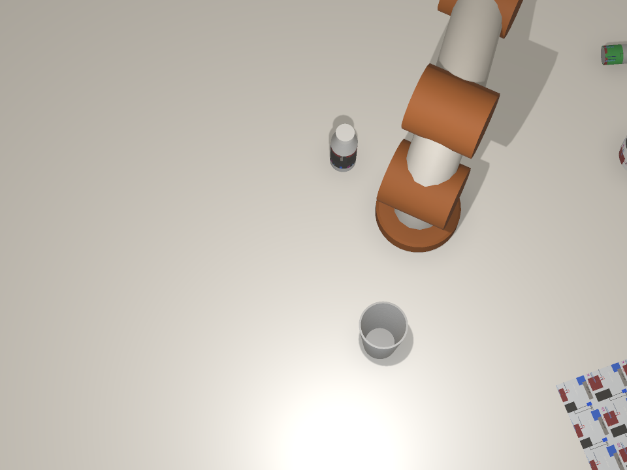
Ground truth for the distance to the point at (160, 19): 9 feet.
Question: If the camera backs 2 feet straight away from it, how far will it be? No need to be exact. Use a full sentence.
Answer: Going by the figure you gave, it's 11 feet.

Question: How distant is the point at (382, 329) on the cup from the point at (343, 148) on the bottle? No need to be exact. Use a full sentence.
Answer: A straight line from the point at (343, 148) on the bottle to the point at (382, 329) on the cup would be 1 foot long.

